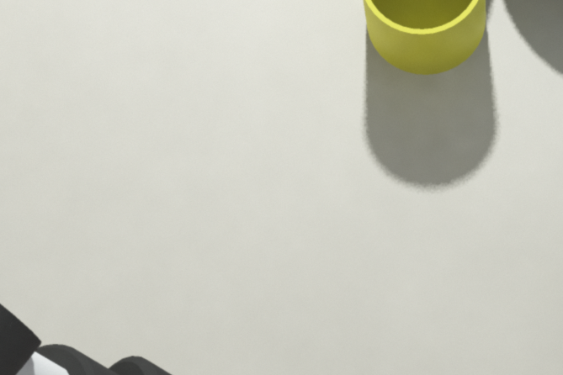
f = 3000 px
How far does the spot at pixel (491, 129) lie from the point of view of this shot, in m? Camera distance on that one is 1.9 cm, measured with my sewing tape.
Roughly 1.85 m. The 1.9 cm figure must have the wrong number or unit.
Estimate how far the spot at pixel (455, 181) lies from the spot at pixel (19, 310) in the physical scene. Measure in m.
0.28 m
